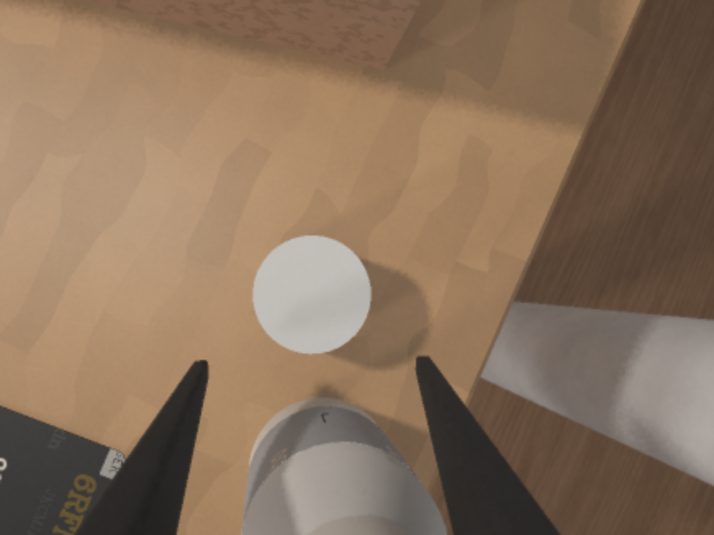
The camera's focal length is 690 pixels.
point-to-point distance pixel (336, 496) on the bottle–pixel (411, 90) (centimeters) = 13
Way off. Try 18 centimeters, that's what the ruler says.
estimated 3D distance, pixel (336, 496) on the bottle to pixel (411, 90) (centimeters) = 18
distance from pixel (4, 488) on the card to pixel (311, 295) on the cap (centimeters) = 15
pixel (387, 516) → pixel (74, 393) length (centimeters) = 16
